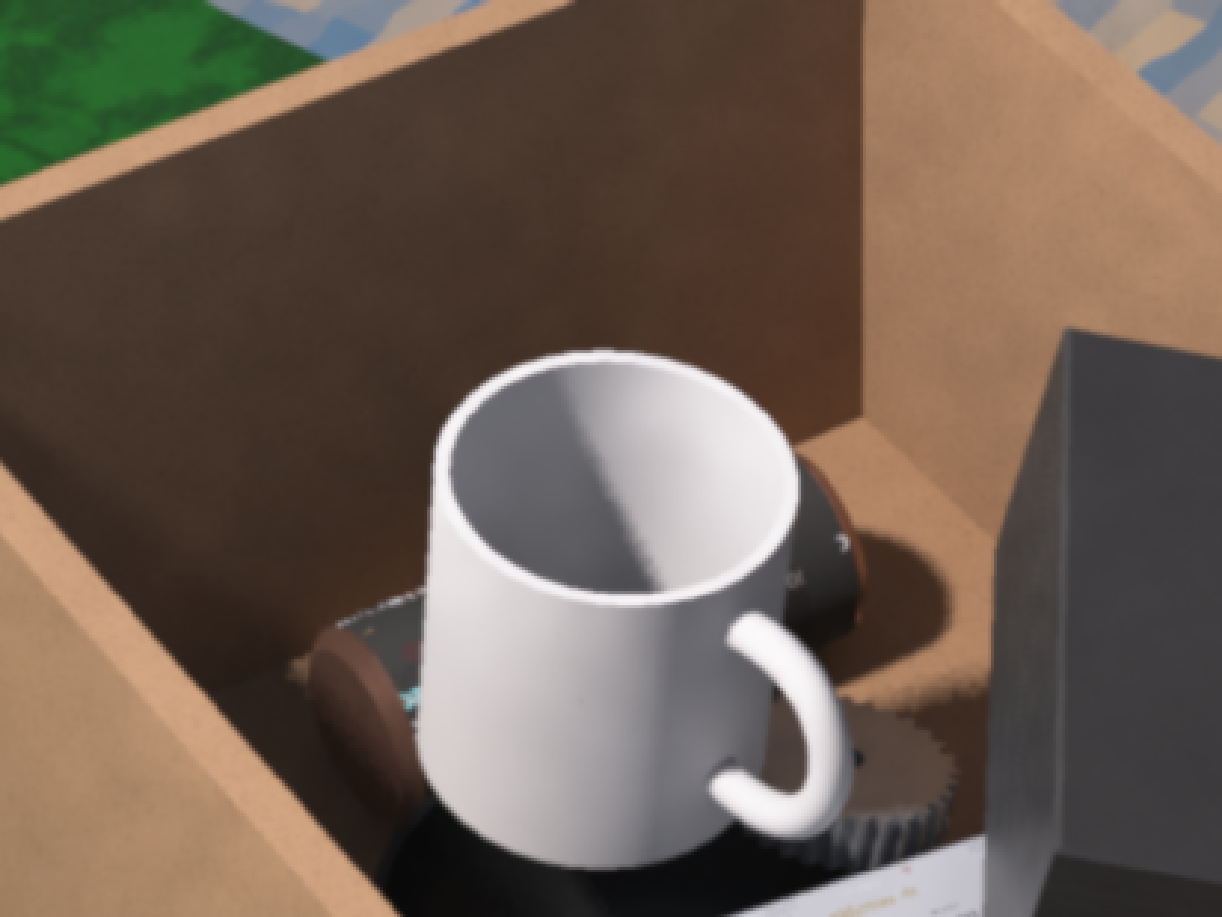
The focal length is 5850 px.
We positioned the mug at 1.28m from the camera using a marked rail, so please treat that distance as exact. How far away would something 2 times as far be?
It works out to 2.56m.
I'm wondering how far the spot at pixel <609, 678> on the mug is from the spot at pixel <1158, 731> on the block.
0.14m
